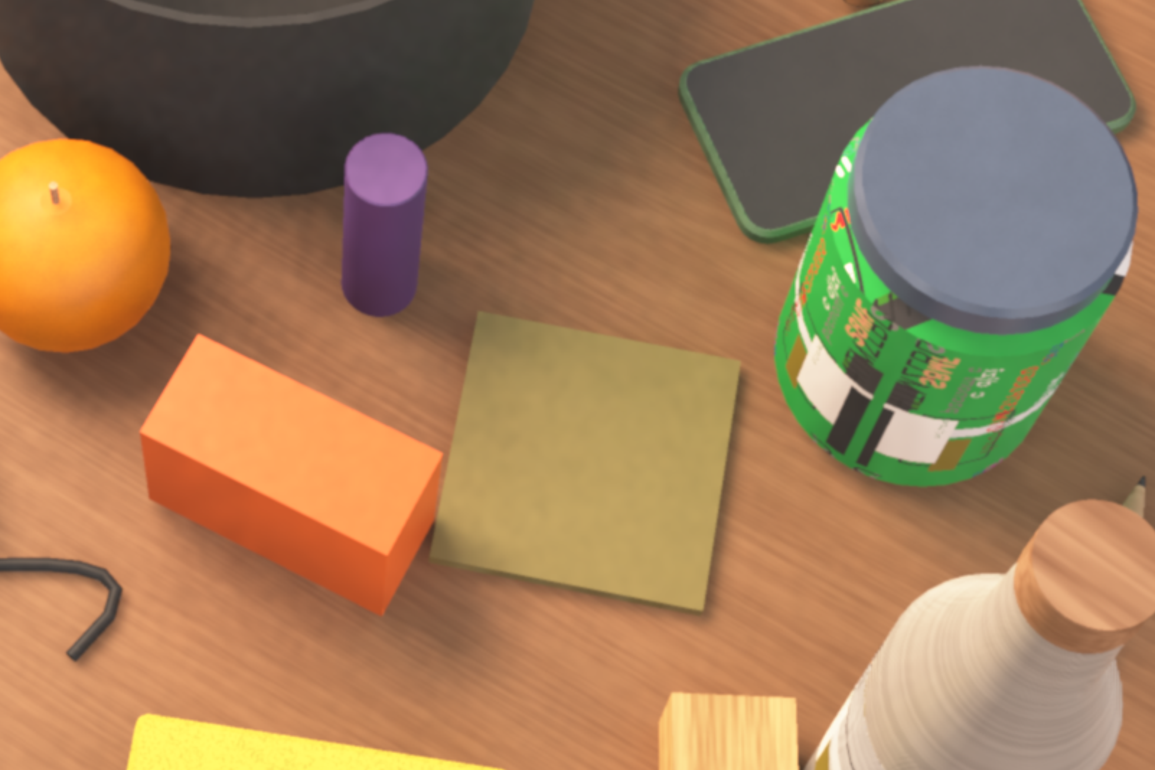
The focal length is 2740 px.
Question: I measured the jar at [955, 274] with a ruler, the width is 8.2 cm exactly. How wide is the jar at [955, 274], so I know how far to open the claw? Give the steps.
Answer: True size ≈ 8.2 cm (from the question)
So the width is 8.2 cm.
